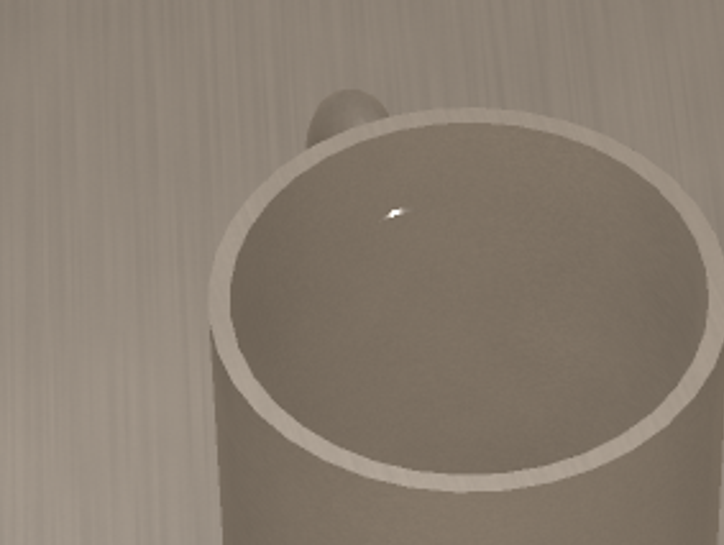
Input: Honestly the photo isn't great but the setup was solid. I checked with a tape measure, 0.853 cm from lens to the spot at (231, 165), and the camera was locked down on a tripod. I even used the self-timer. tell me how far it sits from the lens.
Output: About 0.853 m, going by the photo. Is 0.853 cm a typo?
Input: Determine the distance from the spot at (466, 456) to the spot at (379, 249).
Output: Approximately 0.051 m.
